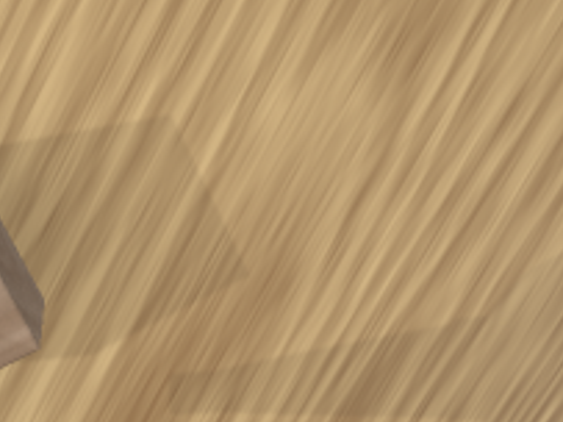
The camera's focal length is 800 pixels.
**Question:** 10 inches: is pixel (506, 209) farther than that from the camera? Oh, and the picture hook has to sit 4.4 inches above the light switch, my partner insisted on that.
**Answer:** no

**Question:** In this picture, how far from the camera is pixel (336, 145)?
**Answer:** It's about 8.1 inches away.

